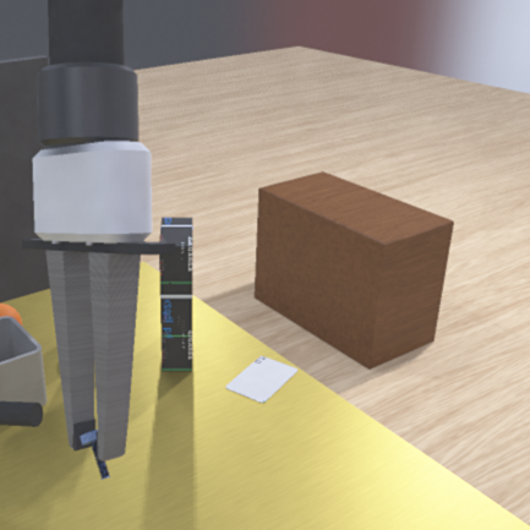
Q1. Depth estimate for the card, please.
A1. Roughly 91.8cm from the viewpoint.

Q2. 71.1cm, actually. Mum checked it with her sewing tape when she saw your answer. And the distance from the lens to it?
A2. 71.1cm, going by the figure you gave.

